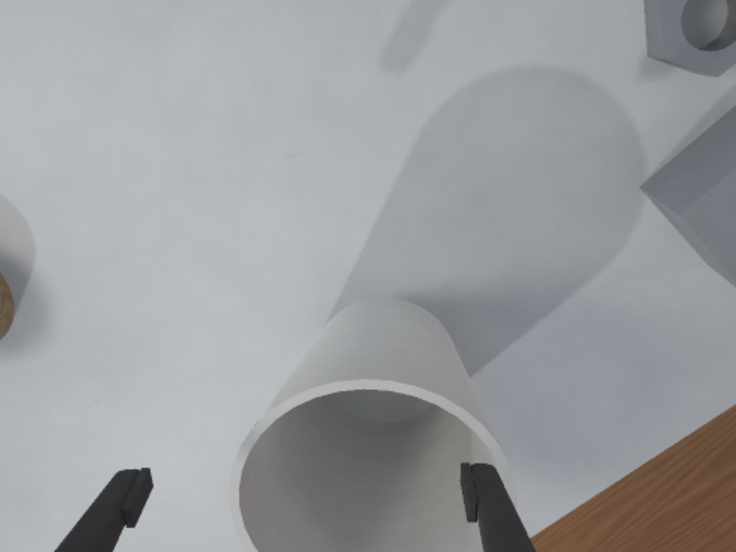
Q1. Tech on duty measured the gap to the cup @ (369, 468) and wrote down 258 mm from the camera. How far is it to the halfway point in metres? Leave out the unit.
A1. 0.129

